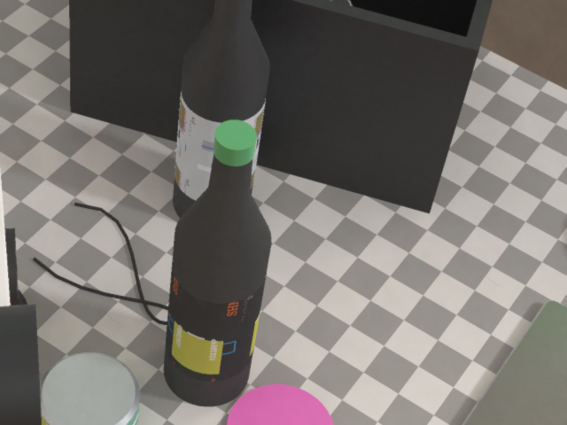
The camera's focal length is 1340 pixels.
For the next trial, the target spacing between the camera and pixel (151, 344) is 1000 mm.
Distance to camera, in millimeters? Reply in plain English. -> 1191 mm, roughly.
